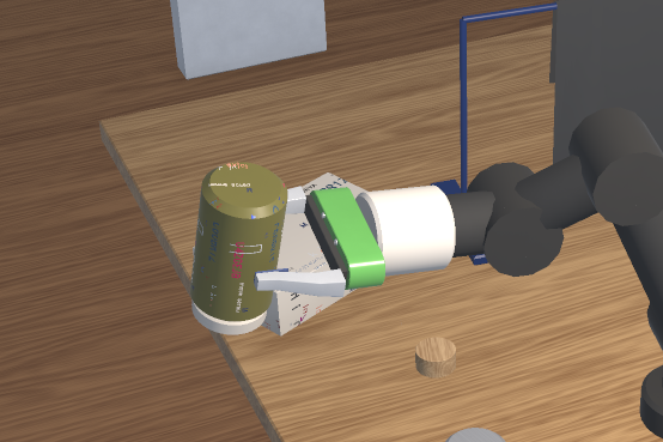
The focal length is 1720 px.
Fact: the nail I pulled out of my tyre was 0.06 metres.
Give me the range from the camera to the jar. 1.36 metres
